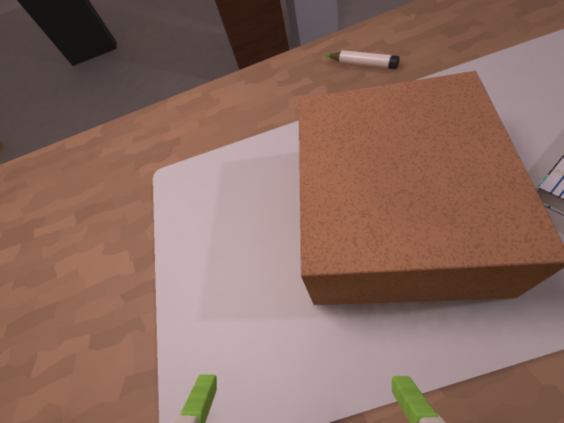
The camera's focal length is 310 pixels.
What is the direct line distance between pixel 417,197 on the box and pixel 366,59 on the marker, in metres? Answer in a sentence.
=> The straight-line distance between pixel 417,197 on the box and pixel 366,59 on the marker is 0.257 m.
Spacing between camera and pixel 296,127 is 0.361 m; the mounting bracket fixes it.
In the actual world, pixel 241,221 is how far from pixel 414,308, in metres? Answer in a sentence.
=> A string stretched from pixel 241,221 to pixel 414,308 would measure 0.171 m.
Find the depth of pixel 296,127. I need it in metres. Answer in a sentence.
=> Relative to the camera, pixel 296,127 sits at a depth of 0.361 m.
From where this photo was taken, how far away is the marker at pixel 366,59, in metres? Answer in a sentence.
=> The camera is separated from the marker at pixel 366,59 by 0.385 m.
